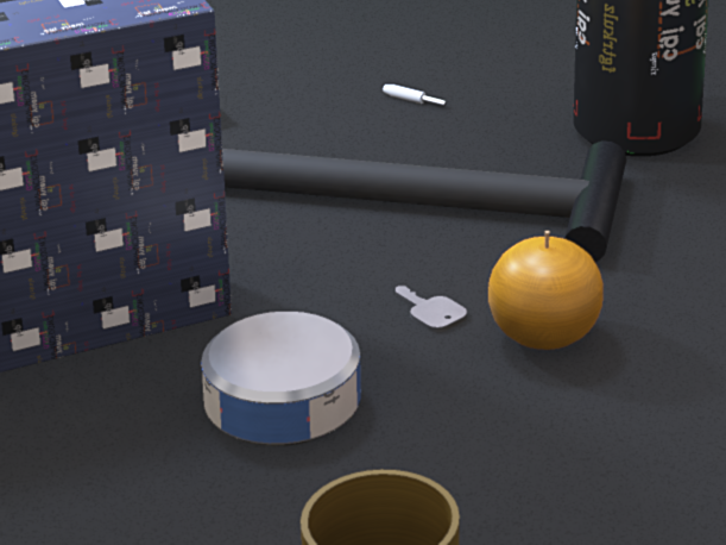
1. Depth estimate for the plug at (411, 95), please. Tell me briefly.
Maybe 149 centimeters.
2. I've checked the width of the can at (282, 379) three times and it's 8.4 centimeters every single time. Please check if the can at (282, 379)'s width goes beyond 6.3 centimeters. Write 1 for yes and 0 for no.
1
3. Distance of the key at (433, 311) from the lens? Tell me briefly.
It's 125.6 centimeters away.
